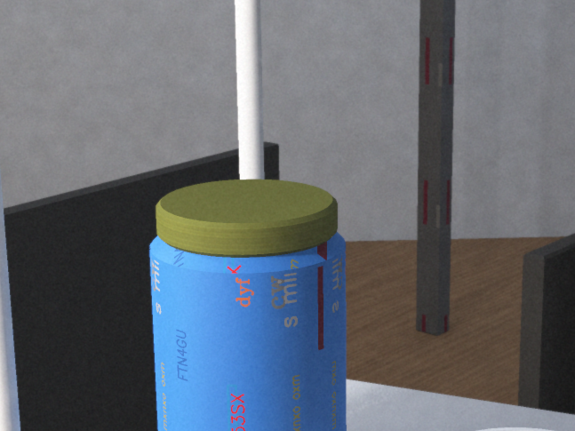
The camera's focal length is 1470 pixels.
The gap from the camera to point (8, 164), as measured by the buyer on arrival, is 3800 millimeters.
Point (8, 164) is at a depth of 3800 millimeters.
